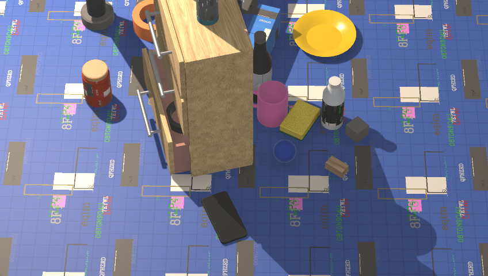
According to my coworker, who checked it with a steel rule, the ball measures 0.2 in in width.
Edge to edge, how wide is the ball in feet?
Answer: About 0.2 feet, going by the photo. Is 0.2 in a typo?
